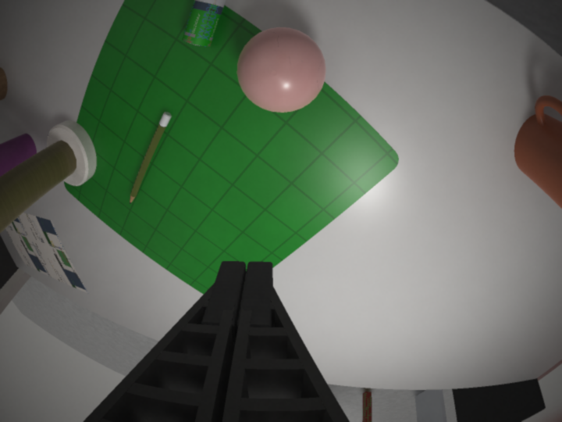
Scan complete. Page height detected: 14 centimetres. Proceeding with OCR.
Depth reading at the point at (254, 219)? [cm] 30.9 centimetres
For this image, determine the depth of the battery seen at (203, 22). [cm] 17.7 centimetres
